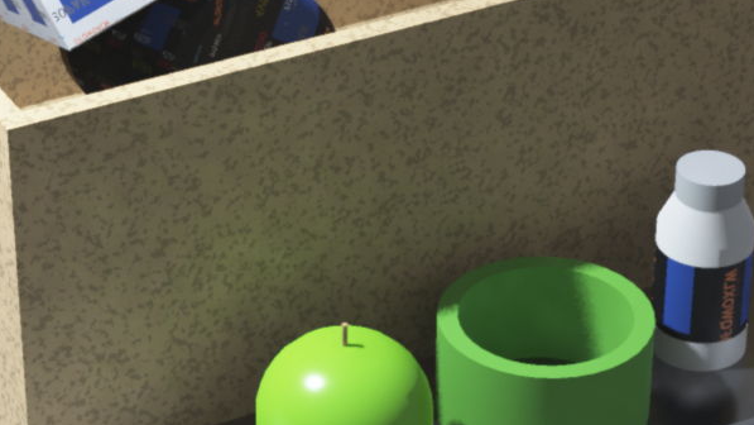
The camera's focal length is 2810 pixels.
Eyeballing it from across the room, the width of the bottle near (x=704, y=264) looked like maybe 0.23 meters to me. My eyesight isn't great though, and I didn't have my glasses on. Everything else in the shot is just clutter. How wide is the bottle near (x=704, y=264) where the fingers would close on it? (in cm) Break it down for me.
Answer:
Depth ≈ 123.6 cm
Edge pixels: (654, 257), (751, 264)
Span in the image = √((751 - 654)² + (264 - 257)²) = 97 px
Actual span = depth × span in the image / focal length = 123.6 × 97 / 2810 = 4.3 cm
